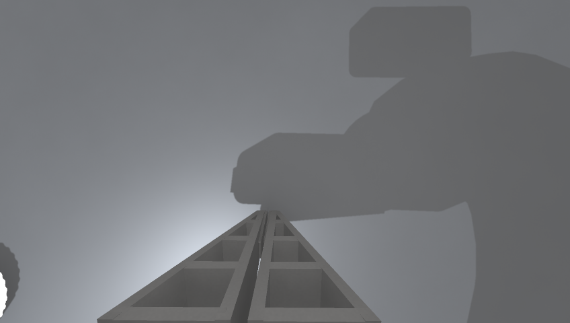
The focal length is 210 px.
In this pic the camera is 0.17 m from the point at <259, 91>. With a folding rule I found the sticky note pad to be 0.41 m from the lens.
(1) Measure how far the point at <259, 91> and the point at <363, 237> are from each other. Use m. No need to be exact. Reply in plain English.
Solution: I get 0.14 m.
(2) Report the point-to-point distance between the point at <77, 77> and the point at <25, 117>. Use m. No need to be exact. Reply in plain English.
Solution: I get 0.06 m.
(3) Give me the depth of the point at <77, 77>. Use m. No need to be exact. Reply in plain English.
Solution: That's 0.18 m.
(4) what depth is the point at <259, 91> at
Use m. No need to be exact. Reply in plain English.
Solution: From what you told me, 0.17 m.
